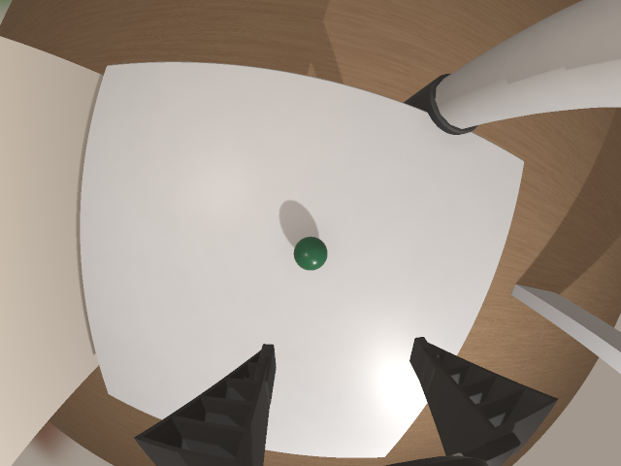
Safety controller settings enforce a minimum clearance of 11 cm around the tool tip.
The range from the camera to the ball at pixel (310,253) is 30.1 cm.
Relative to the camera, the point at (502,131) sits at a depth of 109.1 cm.
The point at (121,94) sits 28.8 cm from the camera.
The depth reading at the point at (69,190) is 36.1 cm.
